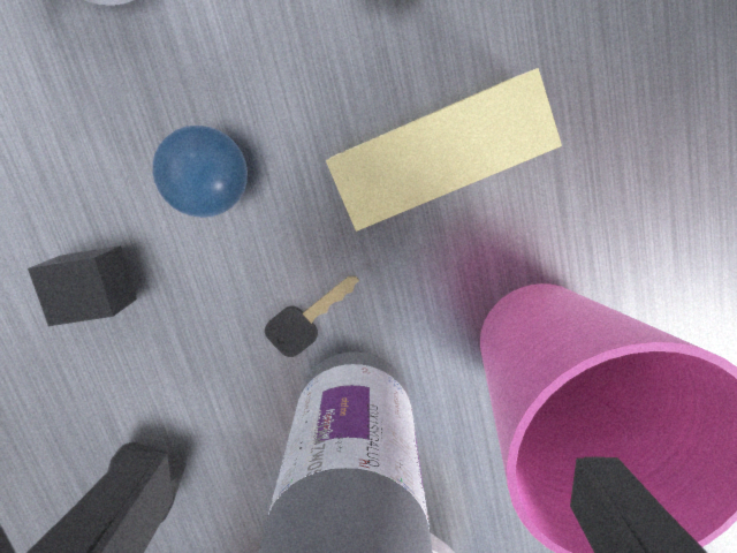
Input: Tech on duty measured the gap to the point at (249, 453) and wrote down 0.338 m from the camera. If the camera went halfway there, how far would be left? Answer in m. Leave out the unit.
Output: 0.169
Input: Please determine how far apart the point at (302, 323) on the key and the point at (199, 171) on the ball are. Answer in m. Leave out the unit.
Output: 0.111
